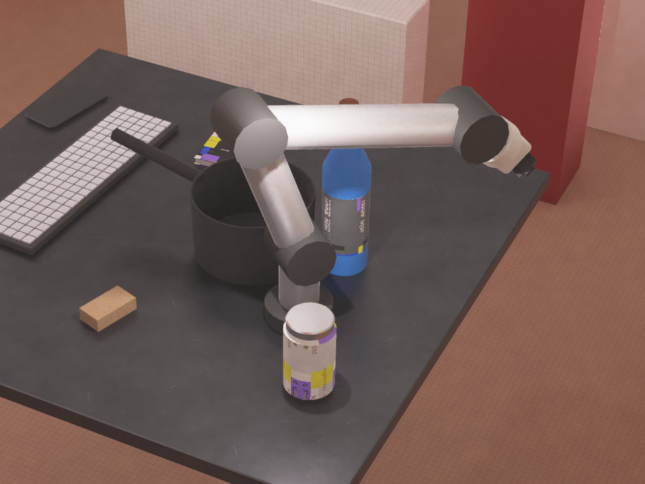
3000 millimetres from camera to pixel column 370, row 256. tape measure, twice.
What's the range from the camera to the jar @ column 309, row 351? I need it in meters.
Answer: 2.58 m.
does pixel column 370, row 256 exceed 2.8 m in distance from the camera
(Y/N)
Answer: Y
